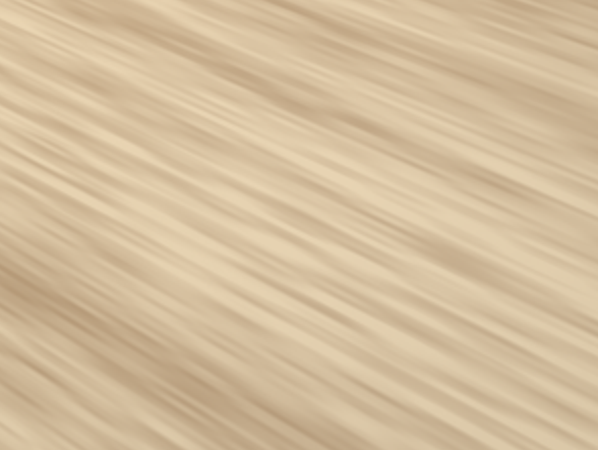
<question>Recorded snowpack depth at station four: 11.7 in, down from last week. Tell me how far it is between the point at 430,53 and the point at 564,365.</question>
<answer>Roughly 3.5 in.</answer>
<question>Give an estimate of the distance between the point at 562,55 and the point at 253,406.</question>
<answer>Around 4.4 in.</answer>
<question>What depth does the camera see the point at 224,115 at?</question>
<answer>Roughly 9.4 in.</answer>
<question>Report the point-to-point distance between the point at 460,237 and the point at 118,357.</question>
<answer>Around 3.5 in, point to point.</answer>
